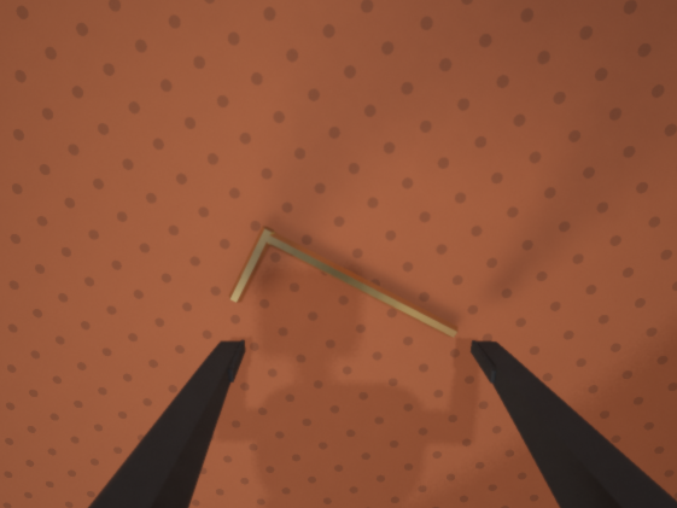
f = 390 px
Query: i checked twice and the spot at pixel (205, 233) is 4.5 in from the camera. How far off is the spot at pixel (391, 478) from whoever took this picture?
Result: around 5.4 in
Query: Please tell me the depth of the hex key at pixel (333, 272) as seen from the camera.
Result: around 4.5 in
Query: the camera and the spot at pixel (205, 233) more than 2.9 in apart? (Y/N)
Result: Y
